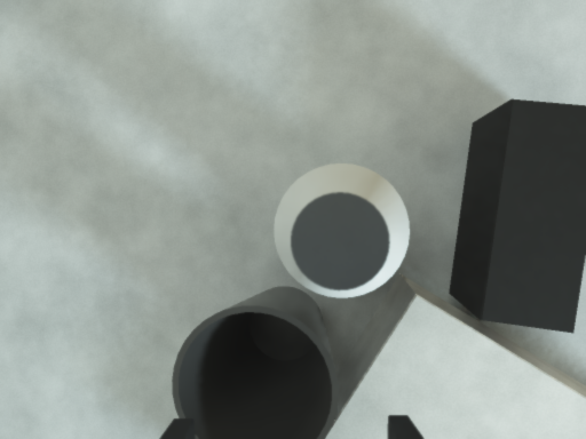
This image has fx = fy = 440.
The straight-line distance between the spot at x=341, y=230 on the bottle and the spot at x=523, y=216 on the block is 13 cm.
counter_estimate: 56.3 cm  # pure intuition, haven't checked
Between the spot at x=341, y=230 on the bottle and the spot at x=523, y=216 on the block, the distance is 13 cm.
